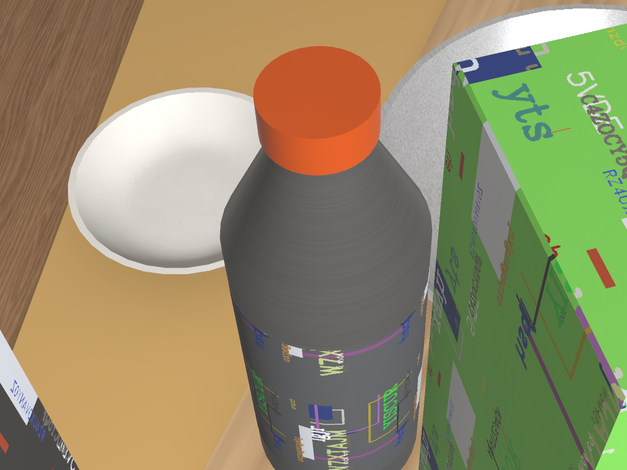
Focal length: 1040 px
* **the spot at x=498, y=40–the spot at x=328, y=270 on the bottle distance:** 0.223 meters.
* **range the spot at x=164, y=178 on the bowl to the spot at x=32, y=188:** 0.894 meters.
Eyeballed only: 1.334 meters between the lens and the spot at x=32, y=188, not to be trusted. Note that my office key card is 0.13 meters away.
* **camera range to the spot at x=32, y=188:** 1.305 meters.
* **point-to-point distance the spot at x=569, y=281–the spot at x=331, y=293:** 0.108 meters.
